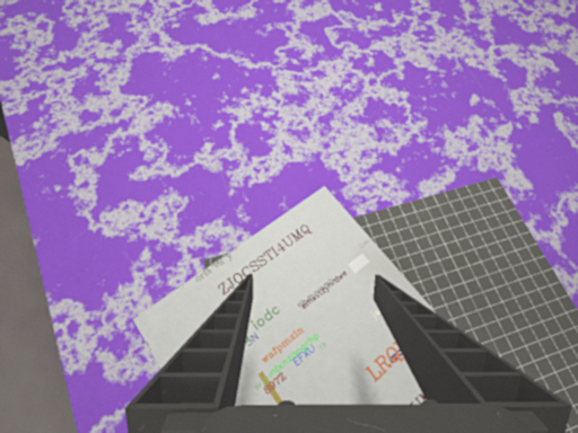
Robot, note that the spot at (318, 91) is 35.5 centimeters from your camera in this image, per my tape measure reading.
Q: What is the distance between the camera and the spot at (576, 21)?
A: 41.4 centimeters
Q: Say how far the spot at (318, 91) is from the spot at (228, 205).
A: 17.2 centimeters
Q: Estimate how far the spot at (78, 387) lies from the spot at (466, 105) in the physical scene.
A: 46.8 centimeters
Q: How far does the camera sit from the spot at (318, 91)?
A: 35.5 centimeters
